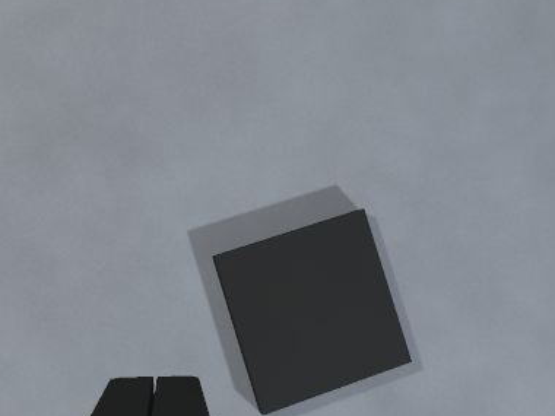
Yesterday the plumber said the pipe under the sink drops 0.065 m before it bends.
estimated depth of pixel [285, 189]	0.265 m
